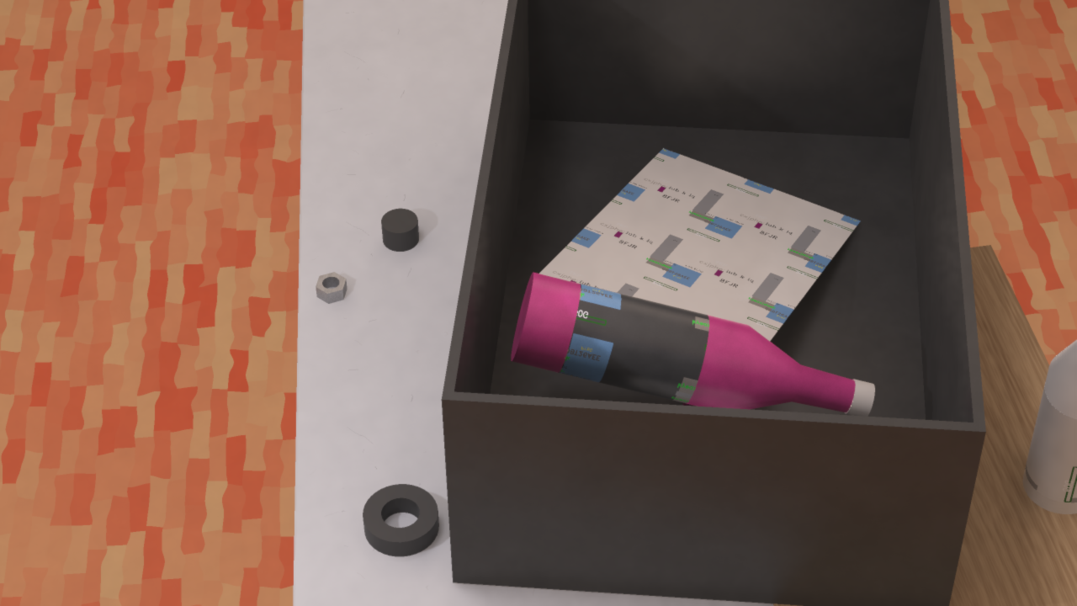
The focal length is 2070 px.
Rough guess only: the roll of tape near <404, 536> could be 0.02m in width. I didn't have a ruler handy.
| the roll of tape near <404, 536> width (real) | 0.06m |
